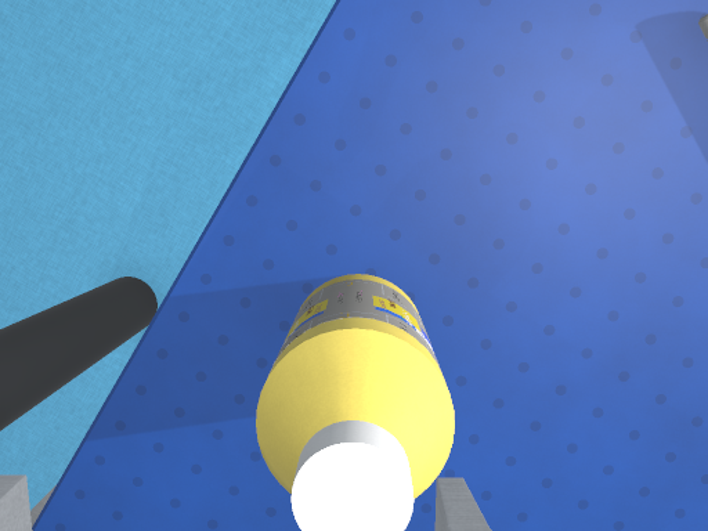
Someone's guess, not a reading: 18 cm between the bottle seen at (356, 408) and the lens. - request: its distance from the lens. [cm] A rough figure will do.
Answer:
16 cm
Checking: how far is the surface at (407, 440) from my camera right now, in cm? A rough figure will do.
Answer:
17 cm
